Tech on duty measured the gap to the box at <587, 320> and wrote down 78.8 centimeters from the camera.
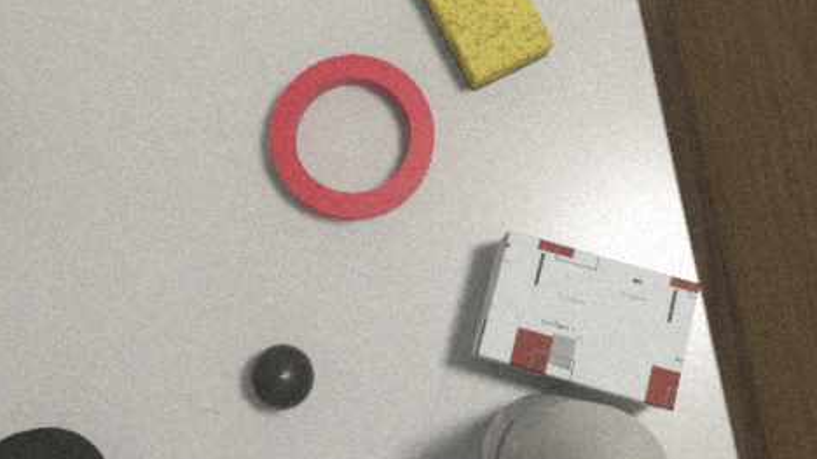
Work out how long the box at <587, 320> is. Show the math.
Depth = 78.8 cm (from the question)
Edges: (487, 292), (685, 348)
Size in the image = sqrt((685 - 487)^2 + (348 - 292)^2) = 206 px
Focal length ≈ 1210 px
Physical size = depth * size in the image / focal length = 78.8 * 206 / 1210 = 13.4 cm
